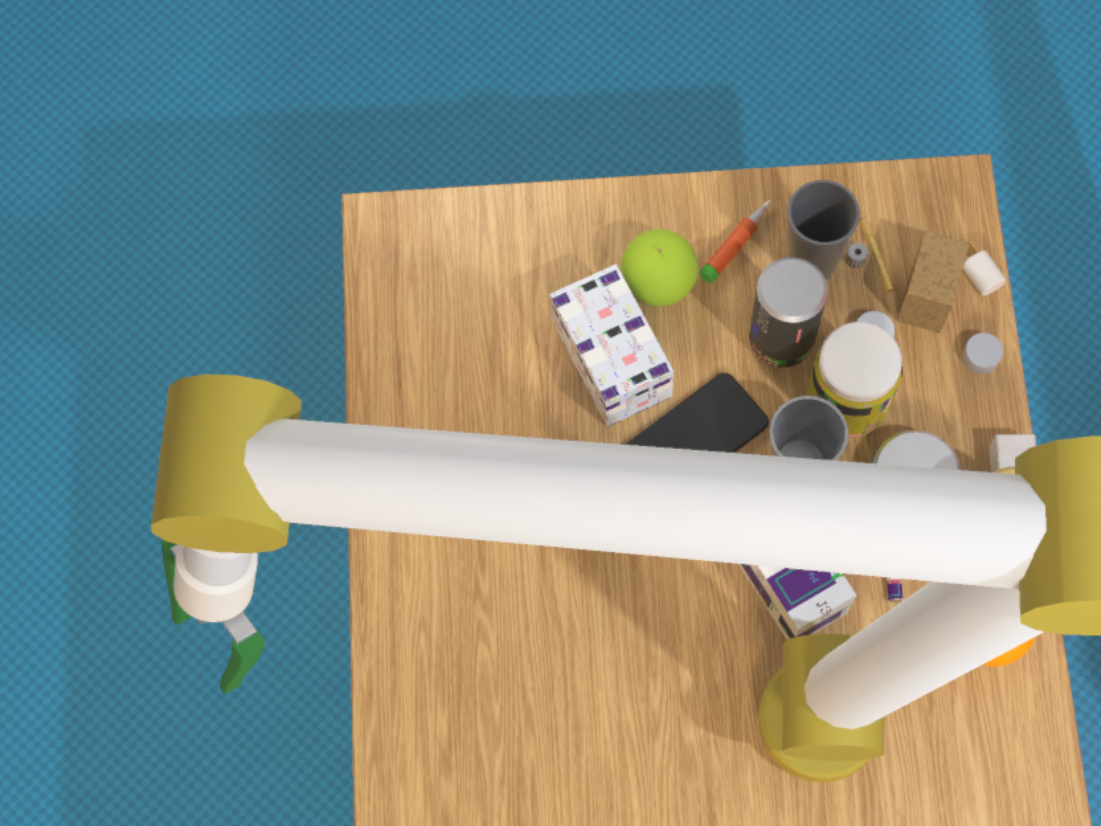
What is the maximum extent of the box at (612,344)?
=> 14cm
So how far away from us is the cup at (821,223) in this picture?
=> 169cm
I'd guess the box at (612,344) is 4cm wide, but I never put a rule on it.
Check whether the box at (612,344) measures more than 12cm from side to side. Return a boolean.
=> false
